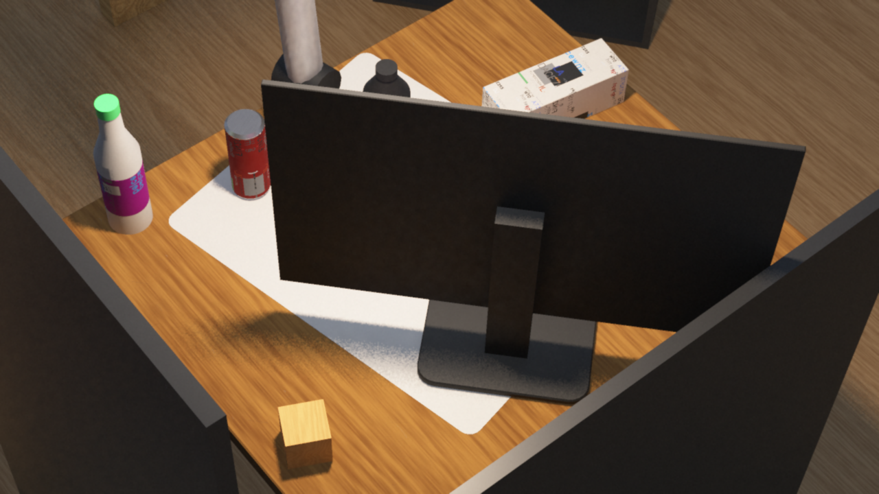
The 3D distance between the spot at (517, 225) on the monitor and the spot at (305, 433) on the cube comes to 0.36 m.
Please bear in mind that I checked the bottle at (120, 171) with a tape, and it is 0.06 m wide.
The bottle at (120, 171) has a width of 0.06 m.
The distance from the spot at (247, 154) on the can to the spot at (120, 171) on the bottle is 0.17 m.
